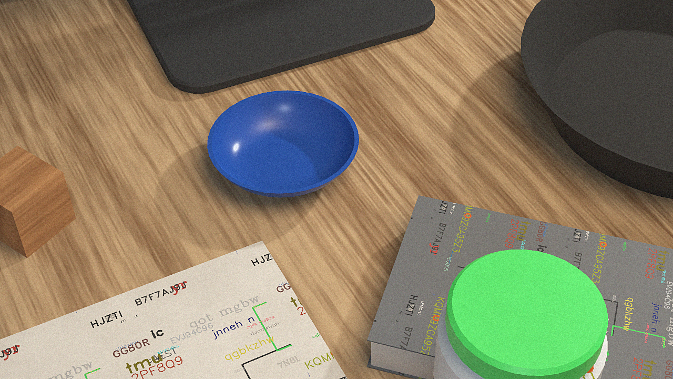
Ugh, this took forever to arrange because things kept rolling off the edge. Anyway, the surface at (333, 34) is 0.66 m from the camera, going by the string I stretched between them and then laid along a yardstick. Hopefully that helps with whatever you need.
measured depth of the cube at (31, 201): 0.53 m
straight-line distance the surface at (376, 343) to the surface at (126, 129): 0.22 m
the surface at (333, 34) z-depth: 0.66 m
